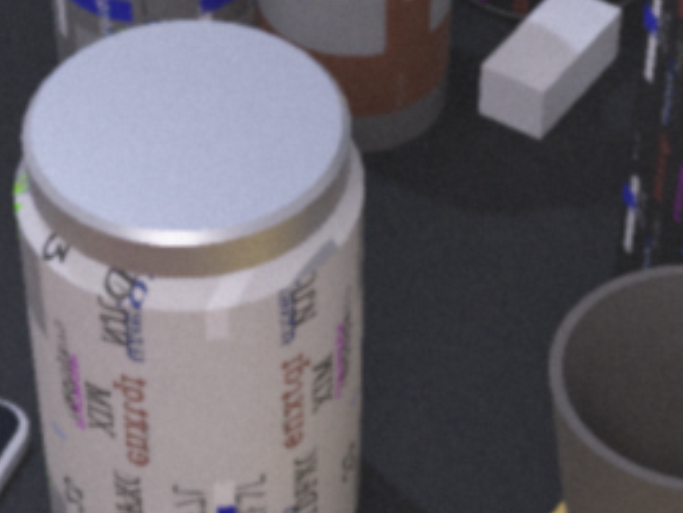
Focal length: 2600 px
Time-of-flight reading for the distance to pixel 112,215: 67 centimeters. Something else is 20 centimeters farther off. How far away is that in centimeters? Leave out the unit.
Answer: 87
